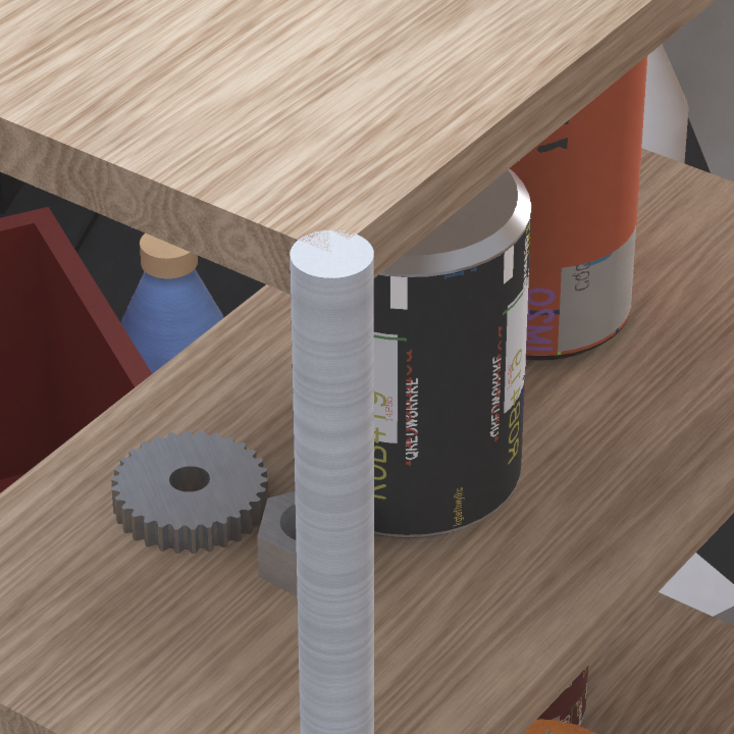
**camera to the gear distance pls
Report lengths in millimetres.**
roughly 924 mm

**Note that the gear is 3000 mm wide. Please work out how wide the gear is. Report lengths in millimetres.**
3000 mm can't be right. It looks like about 50 mm.

